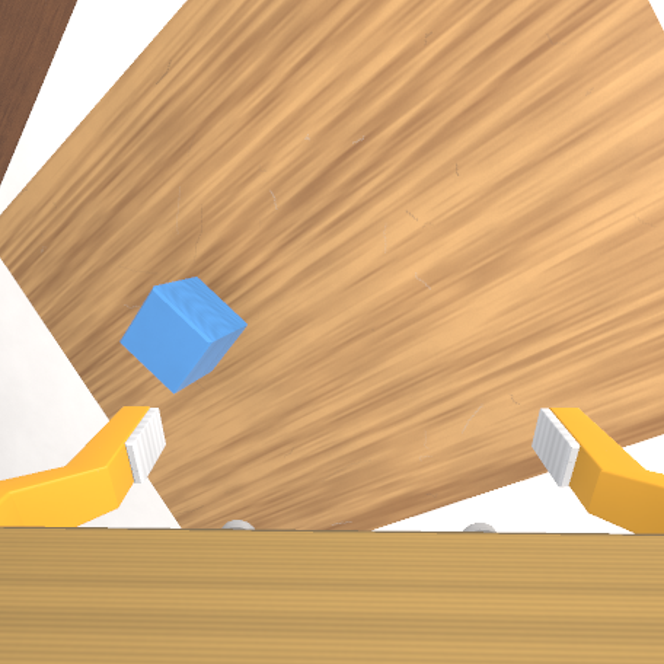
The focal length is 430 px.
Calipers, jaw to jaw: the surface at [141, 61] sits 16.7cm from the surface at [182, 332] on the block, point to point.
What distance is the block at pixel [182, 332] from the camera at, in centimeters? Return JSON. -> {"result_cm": 24.8}
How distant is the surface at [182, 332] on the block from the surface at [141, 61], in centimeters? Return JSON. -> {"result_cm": 16.7}
